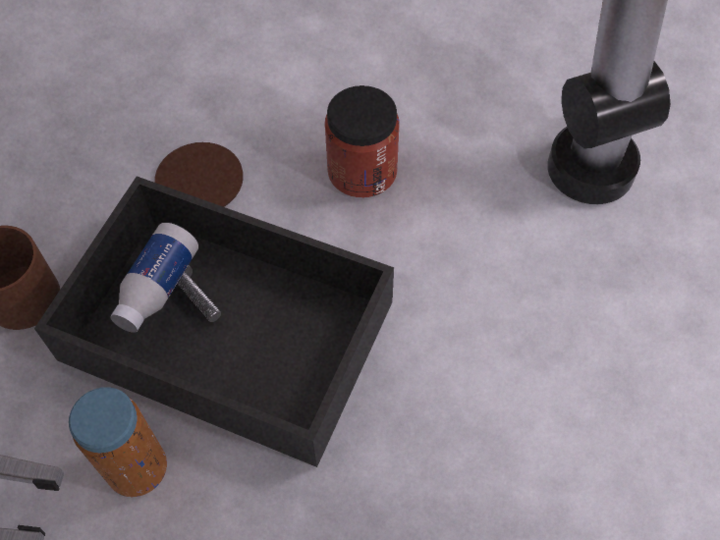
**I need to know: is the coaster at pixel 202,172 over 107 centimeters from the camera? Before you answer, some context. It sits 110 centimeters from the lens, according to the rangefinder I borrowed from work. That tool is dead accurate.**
yep

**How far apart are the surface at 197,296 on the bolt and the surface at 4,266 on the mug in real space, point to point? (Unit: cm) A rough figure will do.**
23

